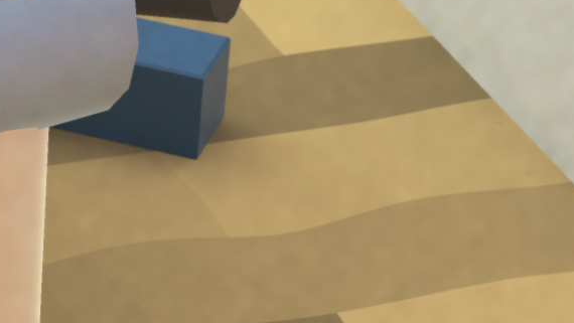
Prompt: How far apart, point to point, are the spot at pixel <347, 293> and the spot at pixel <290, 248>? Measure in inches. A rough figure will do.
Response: 1

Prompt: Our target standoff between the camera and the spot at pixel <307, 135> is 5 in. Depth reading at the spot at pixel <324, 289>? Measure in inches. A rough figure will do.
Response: 30

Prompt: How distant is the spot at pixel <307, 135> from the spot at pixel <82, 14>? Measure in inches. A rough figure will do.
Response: 12

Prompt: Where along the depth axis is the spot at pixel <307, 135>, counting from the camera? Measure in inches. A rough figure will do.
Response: 33

